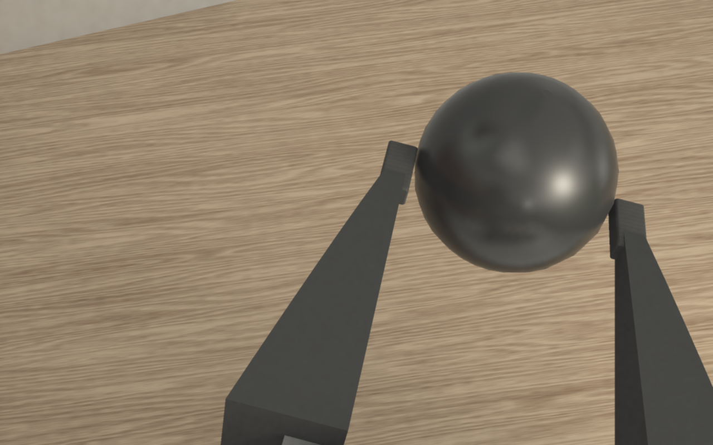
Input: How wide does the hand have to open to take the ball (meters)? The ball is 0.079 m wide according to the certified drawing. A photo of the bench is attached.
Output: 0.079
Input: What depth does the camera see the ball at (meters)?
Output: 0.309
